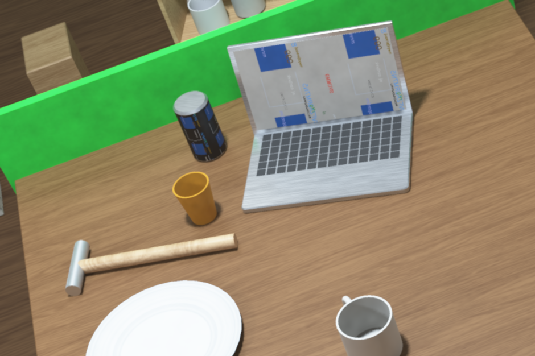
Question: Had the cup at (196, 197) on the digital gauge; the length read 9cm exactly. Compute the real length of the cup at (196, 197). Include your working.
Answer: Actual span ≈ 9.0 cm (your figure)
There's nothing to calculate: the length is 9.0 cm.
